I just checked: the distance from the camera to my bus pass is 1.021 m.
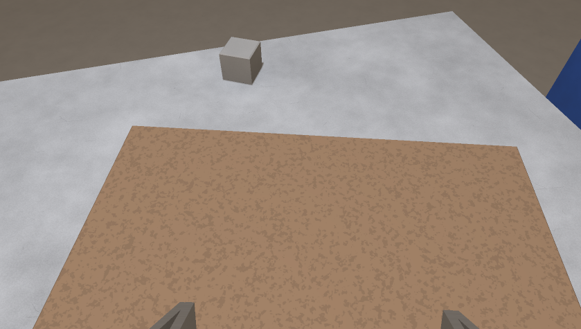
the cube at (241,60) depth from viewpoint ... 0.349 m
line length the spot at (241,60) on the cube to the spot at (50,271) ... 0.213 m
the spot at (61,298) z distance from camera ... 0.14 m
